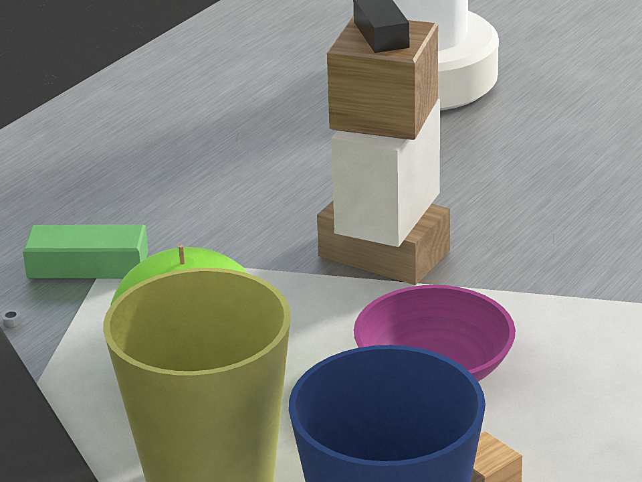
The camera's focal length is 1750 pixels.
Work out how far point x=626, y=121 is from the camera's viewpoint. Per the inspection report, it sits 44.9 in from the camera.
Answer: 44.9 in
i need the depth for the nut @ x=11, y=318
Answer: 37.9 in
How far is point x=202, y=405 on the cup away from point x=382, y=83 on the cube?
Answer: 9.5 in
